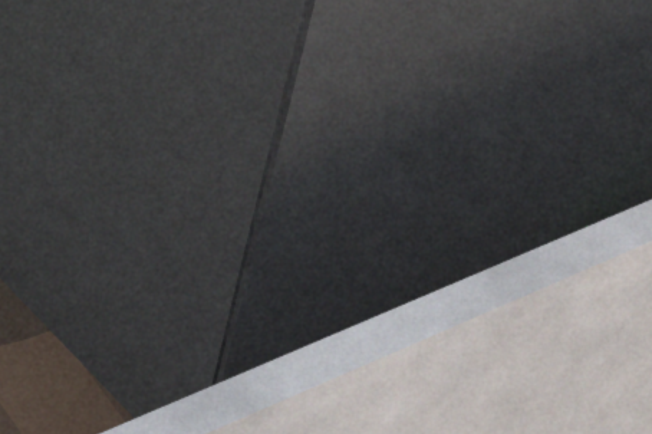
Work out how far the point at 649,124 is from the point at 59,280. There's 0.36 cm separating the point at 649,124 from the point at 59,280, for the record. Roughly 0.36 m. The 0.36 cm figure must have the wrong number or unit.
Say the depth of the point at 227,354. Estimated at 1.84 m.
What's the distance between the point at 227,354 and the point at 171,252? They're about 0.06 m apart.
